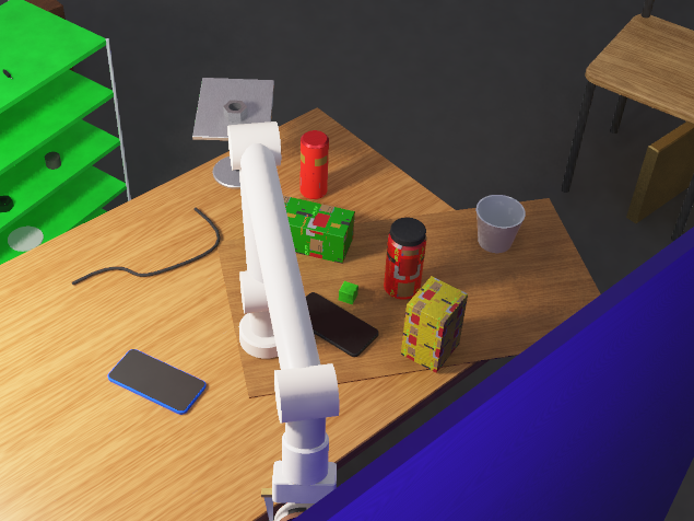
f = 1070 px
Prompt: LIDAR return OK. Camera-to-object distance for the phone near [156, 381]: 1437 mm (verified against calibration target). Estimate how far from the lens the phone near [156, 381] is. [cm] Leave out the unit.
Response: 143.7

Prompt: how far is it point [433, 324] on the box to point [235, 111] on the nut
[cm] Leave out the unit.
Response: 46.8

